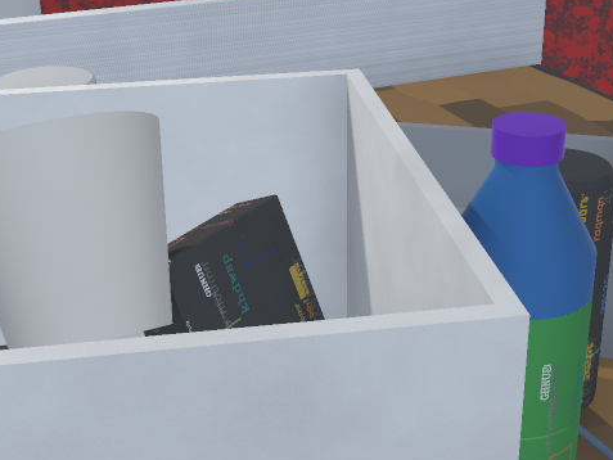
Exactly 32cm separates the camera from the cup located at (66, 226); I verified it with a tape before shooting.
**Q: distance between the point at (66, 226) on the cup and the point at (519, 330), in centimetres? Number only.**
14

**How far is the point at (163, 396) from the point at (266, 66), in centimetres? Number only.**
63.4

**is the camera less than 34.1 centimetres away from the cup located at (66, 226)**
Yes

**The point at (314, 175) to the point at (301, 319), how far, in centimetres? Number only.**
7.9

